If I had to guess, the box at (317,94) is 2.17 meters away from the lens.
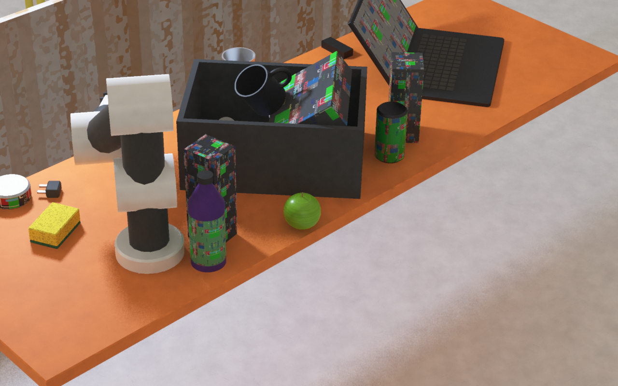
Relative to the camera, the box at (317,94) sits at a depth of 2.67 meters.
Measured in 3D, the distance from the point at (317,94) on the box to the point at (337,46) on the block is 0.56 meters.
